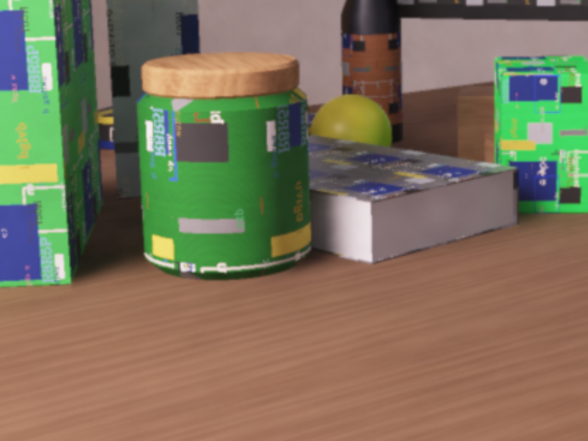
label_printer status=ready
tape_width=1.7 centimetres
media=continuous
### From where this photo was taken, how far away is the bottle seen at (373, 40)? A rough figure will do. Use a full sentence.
The distance between the lens and the bottle seen at (373, 40) is 105 centimetres.

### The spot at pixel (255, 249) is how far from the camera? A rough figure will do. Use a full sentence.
The z-distance from the camera to the spot at pixel (255, 249) is 70 centimetres.

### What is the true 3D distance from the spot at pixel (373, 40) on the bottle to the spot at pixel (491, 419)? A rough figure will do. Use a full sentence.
The spot at pixel (373, 40) on the bottle and the spot at pixel (491, 419) are 59 centimetres apart.

